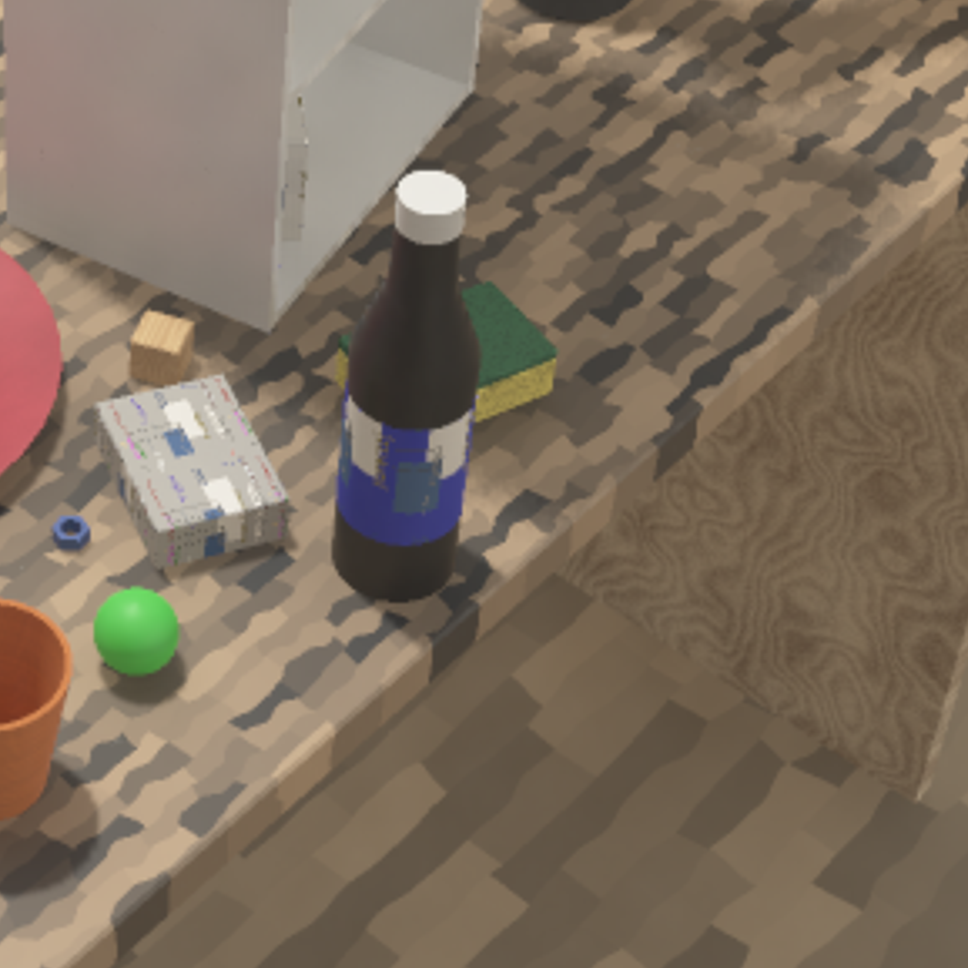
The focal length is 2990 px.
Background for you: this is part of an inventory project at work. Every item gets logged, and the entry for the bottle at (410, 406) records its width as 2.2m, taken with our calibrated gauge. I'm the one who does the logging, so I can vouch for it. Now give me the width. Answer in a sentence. That 2.2m doesn't fit this picture. I'd estimate 0.06m.
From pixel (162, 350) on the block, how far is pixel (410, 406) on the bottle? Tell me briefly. 0.21m
